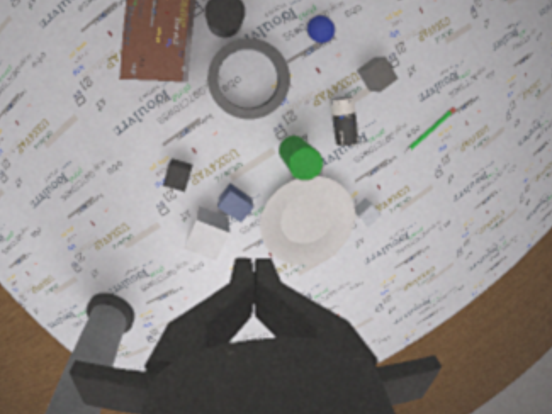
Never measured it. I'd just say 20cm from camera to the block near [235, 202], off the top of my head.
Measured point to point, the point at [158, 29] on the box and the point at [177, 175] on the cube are 18.1cm apart.
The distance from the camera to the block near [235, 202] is 40.3cm.
